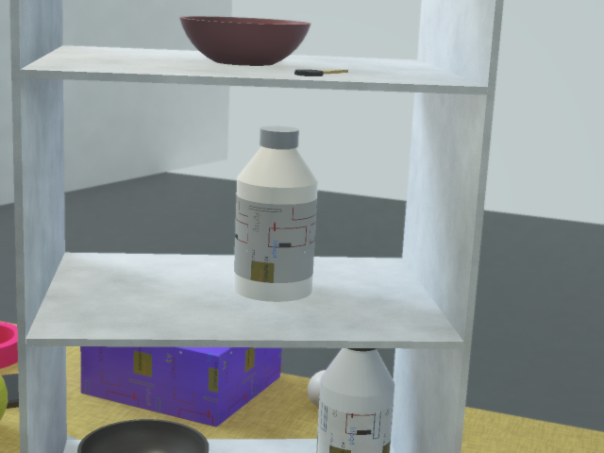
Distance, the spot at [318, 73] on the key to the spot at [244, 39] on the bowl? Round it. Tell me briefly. Just about 6 cm.
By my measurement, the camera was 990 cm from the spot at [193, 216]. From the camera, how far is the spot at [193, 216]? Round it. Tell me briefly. 990 cm.
